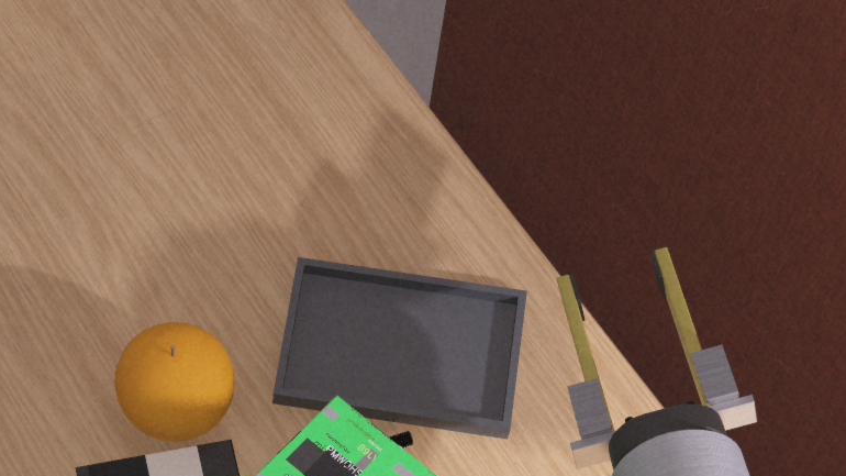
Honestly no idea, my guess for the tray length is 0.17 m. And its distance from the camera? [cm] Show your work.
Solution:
Actual size ≈ 15.1 cm
Edges: (284, 329), (518, 365)
Size in the image = sqrt((518 - 284)^2 + (365 - 329)^2) = 237 px
Focal length ≈ 1960 px
Distance from the camera = focal length * actual size / size in the image = 1960 * 15.1 / 237 = 124.9 cm
